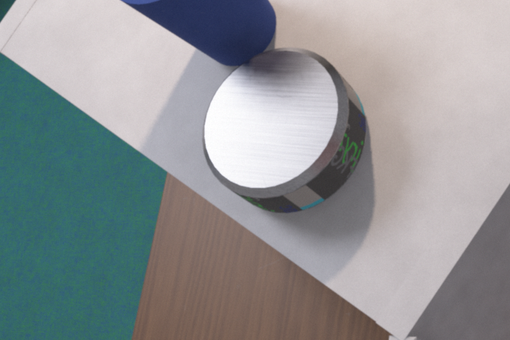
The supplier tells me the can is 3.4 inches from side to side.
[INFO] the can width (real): 3.4 inches.
